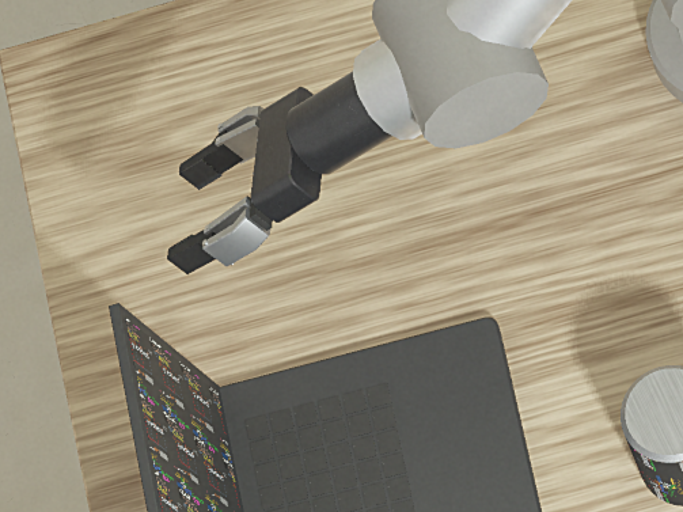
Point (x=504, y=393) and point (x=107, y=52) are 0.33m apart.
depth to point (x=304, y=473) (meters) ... 2.3
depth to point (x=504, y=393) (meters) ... 2.29
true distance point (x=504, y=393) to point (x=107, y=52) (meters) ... 0.33
